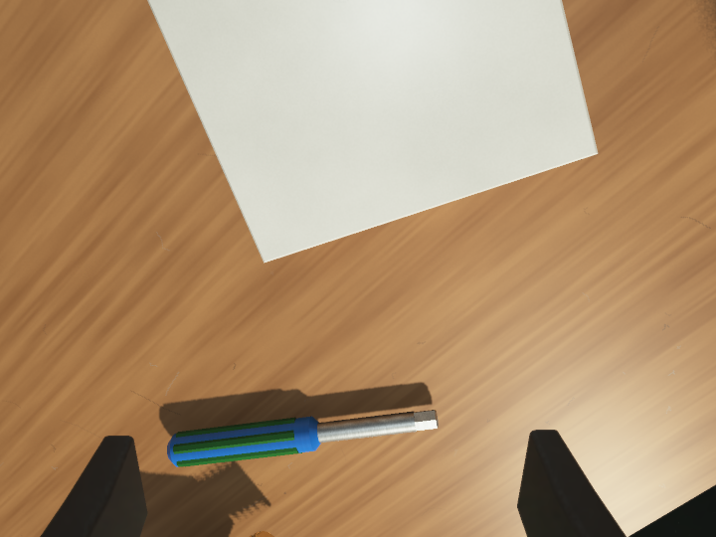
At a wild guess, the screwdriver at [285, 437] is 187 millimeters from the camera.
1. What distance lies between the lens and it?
287 millimeters
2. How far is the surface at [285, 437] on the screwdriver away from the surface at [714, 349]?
190 millimeters
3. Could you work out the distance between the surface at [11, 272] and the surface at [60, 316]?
28 millimeters
